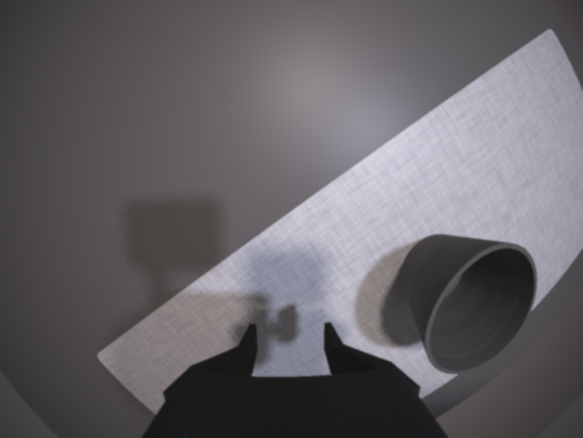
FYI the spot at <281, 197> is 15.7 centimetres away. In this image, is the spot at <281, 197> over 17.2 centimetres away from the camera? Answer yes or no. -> no
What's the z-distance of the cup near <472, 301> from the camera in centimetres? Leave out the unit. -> 14.1
